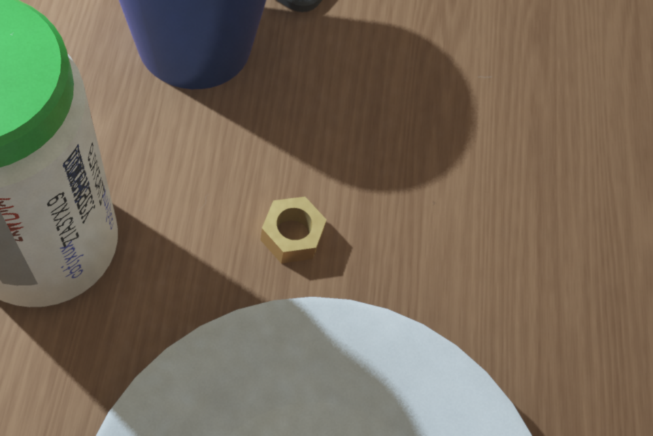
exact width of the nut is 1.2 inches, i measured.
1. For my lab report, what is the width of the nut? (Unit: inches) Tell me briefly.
1.2 inches, as you mentioned.
